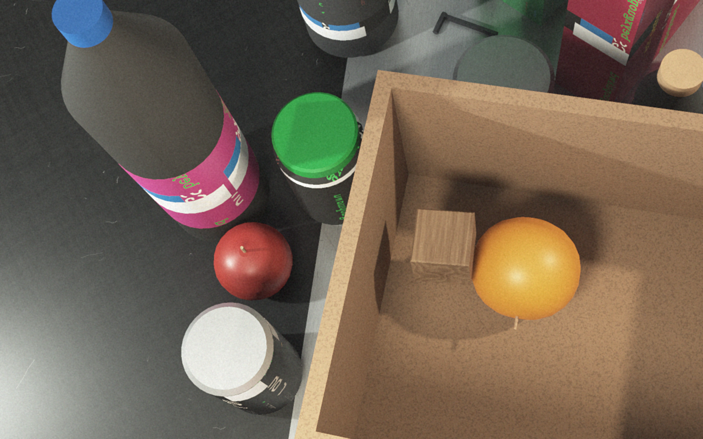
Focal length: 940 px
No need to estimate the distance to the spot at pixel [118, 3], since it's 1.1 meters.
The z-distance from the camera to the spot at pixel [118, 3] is 1.1 meters.
